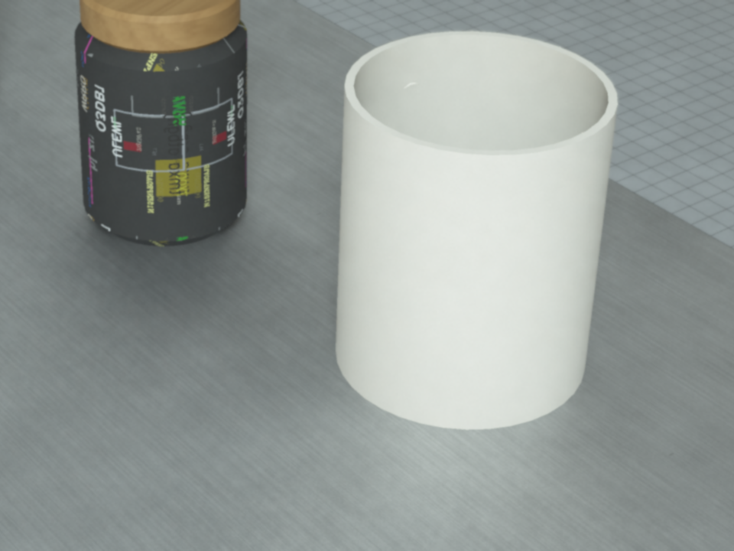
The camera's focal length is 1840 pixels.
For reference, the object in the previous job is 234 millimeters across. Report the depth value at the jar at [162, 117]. Roughly 684 millimeters from the viewpoint.
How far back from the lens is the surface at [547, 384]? Roughly 631 millimeters from the viewpoint.
